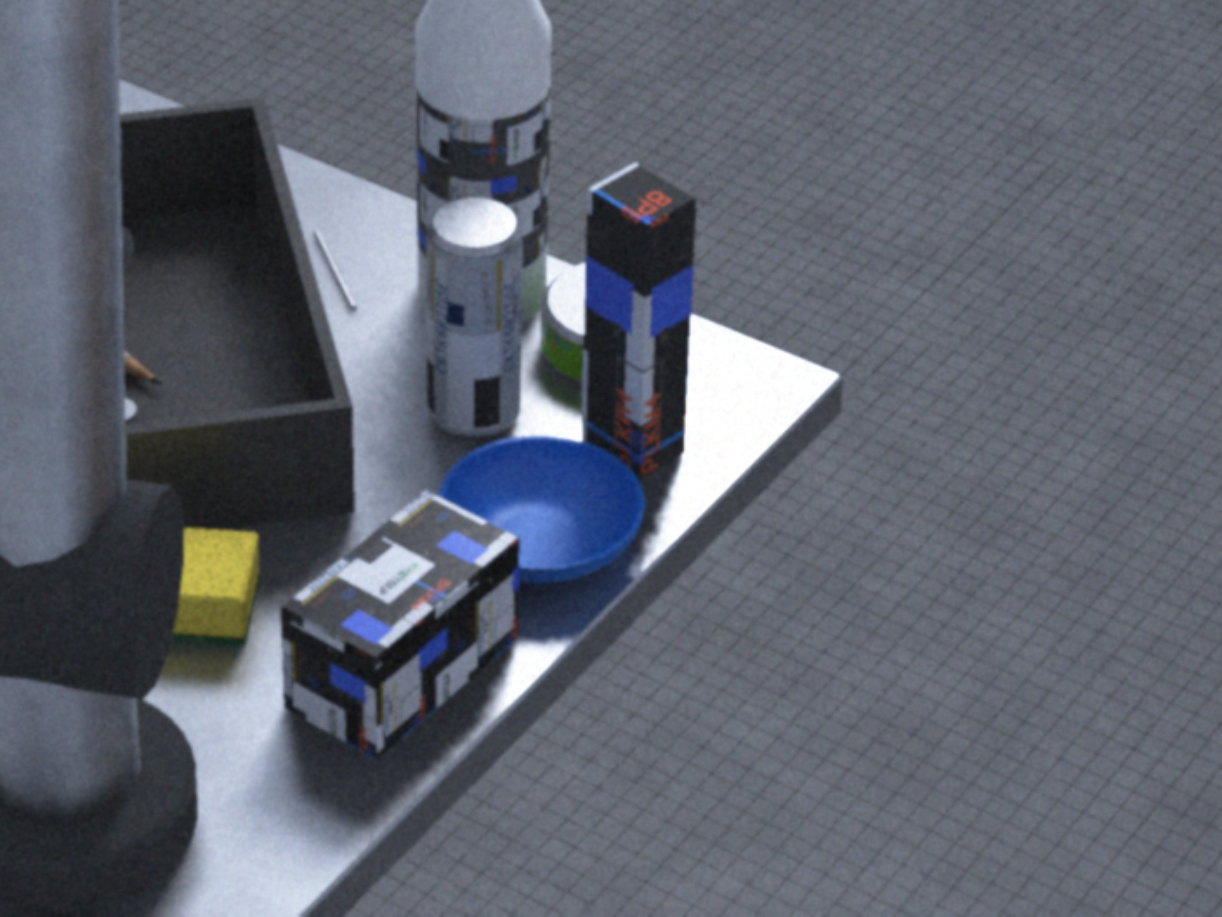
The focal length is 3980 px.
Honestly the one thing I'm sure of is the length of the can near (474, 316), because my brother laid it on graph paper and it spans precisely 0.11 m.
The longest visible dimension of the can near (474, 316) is 0.11 m.
